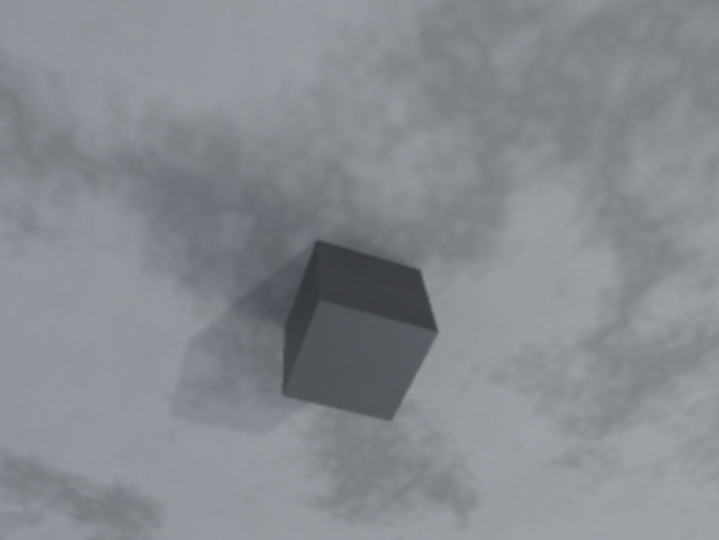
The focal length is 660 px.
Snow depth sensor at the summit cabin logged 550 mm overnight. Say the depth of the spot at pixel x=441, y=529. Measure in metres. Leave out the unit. 0.344
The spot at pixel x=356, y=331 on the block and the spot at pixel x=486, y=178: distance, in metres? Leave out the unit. 0.074
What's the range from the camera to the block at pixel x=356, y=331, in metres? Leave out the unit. 0.223
